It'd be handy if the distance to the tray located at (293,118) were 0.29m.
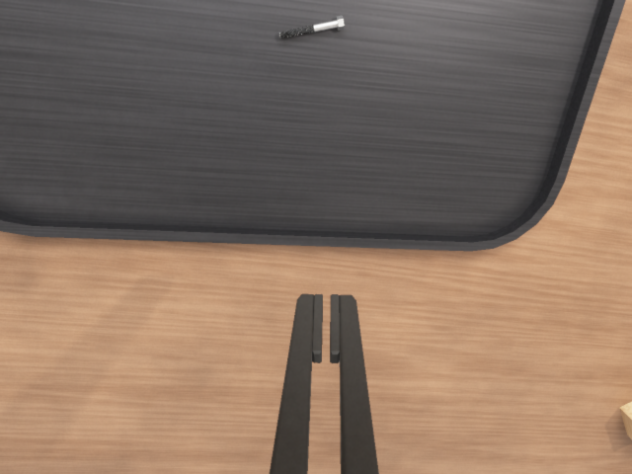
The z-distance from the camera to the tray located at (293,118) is 0.2m.
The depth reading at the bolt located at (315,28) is 0.18m.
